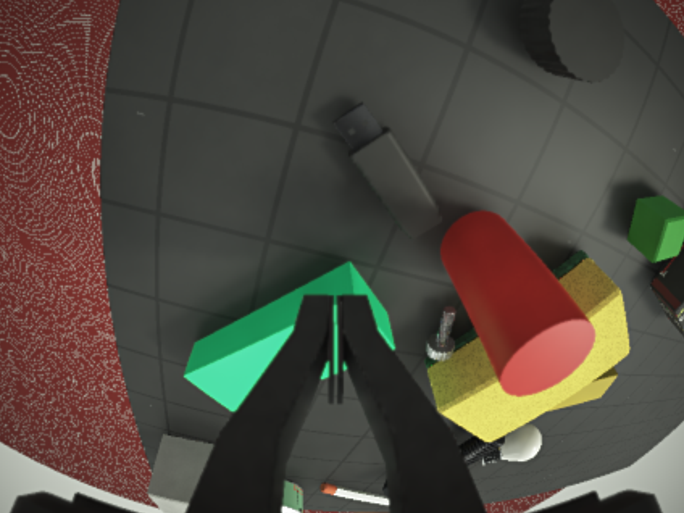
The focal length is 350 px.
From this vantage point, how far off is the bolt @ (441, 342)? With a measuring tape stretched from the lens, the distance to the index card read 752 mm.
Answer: 160 mm.
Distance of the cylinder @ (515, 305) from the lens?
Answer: 90 mm.
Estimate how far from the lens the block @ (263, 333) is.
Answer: 138 mm.
